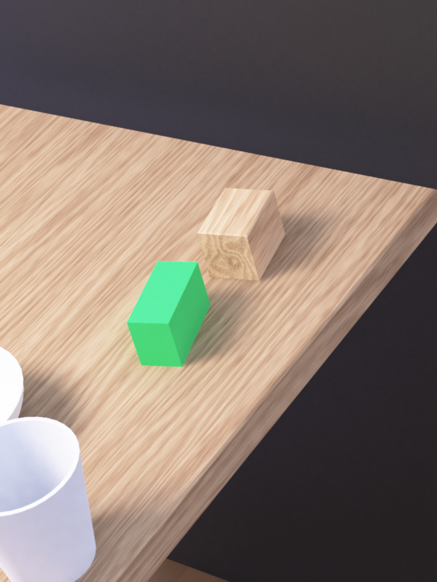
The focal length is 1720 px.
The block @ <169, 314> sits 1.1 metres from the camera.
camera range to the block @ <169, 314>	1.1 metres.
